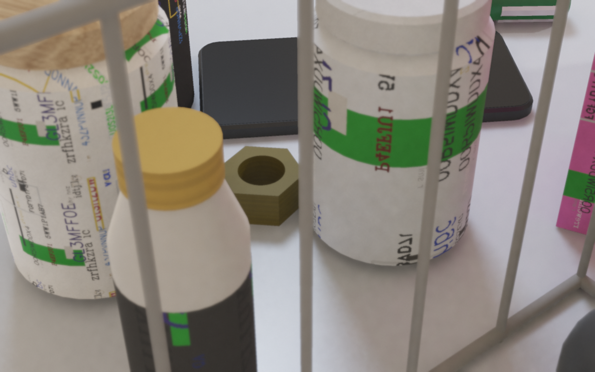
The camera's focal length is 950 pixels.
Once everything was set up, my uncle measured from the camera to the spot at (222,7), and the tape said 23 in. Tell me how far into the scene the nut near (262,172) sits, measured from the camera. 17.6 in
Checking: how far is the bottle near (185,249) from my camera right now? 11.1 in
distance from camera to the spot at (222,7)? 23 in
